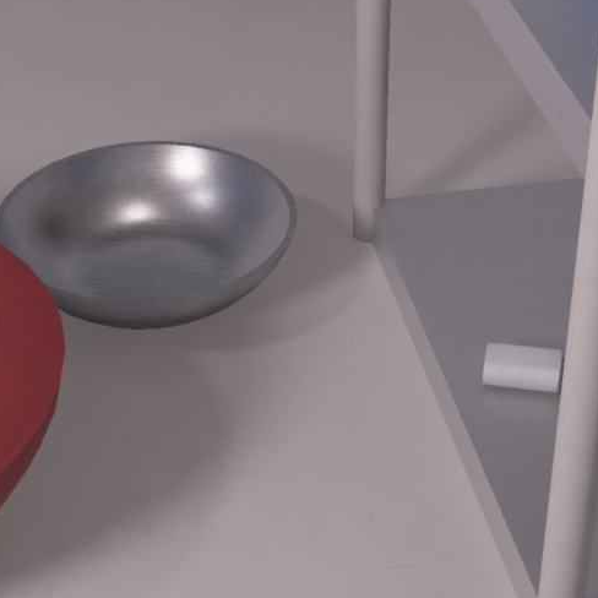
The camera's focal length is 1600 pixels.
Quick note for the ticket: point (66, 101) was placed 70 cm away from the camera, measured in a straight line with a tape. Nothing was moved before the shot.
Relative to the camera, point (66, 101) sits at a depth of 70 cm.
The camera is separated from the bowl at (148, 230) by 61 cm.
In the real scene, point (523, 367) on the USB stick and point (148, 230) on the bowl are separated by 17 cm, point to point.
